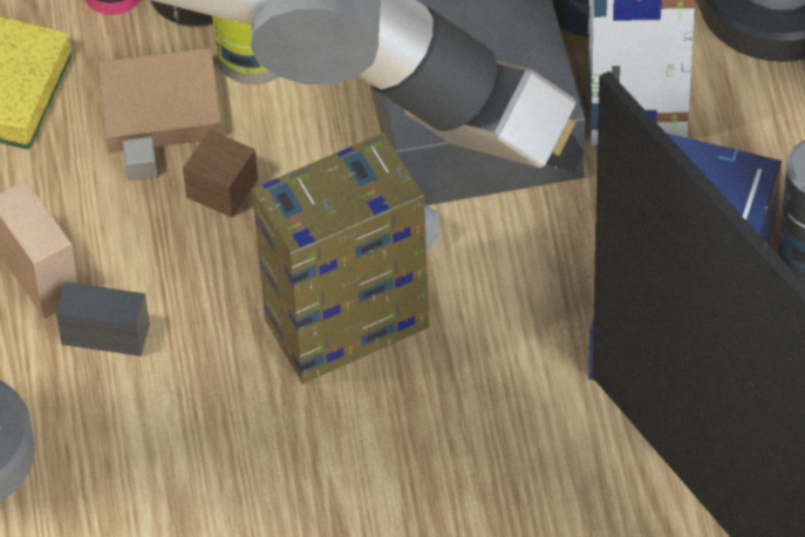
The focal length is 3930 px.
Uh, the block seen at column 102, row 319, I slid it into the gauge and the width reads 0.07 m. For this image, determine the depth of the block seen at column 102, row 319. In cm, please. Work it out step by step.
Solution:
True size = 7.0 cm (given)
Opposite edges: (56, 312), (149, 325)
Size in pixels = sqrt((149 - 56)^2 + (325 - 312)^2) = 94 px
Depth = focal length * true size / size in pixels = 3930 * 7.0 / 94 = 292.7 cm
